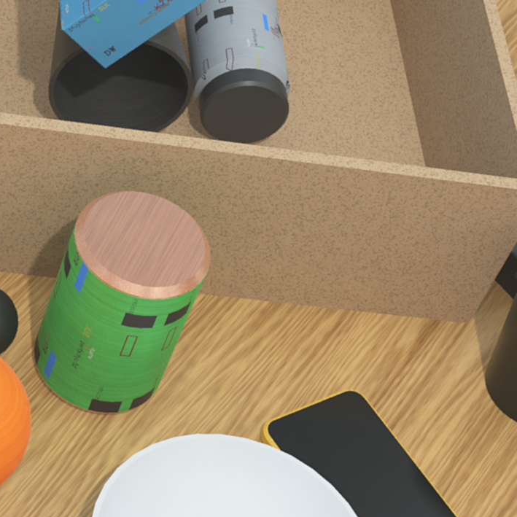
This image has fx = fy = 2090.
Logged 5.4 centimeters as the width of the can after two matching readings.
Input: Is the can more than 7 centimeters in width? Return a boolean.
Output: False
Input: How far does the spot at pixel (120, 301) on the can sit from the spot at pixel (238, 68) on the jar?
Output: Straight line: 18.9 centimeters.
